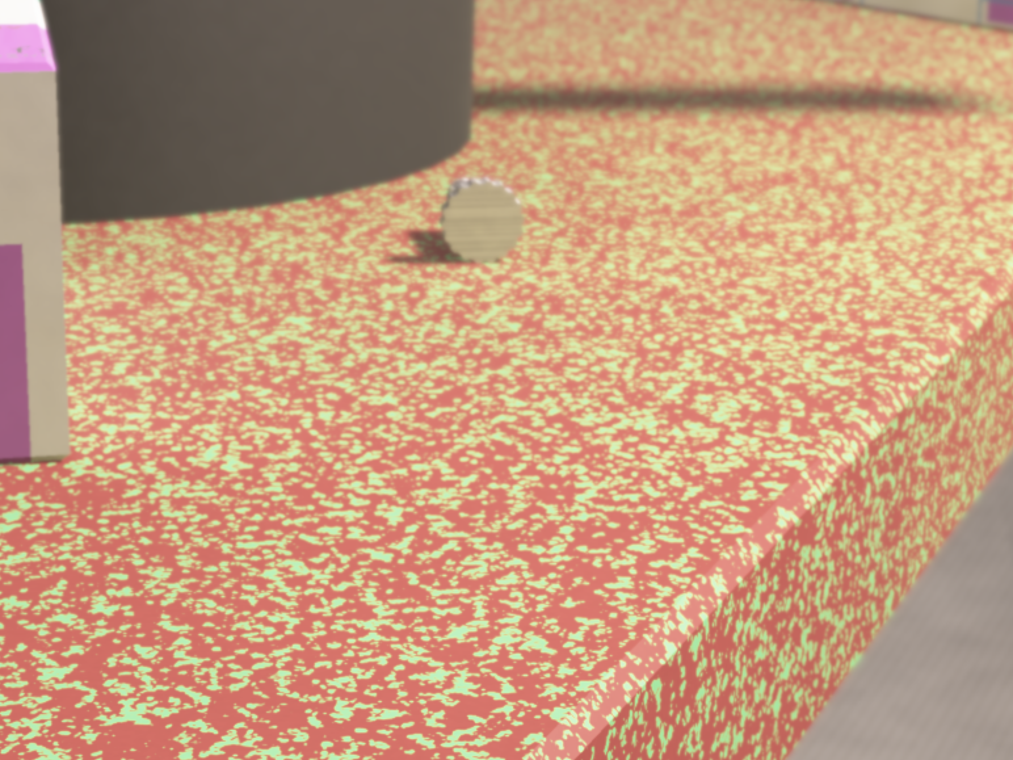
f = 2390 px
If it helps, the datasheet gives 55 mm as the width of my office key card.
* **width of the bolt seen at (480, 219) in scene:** 12 mm
